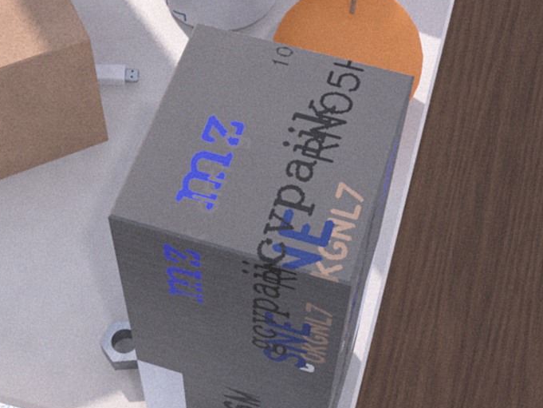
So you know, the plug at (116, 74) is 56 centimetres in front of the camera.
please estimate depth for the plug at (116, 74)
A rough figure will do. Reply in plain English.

Depth: 56 centimetres.

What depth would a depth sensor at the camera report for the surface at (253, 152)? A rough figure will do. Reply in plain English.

Depth: 30 centimetres.

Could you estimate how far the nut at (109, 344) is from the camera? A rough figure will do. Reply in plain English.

The camera is 47 centimetres from the nut at (109, 344).

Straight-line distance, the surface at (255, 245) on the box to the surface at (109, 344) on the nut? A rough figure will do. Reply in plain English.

21 centimetres

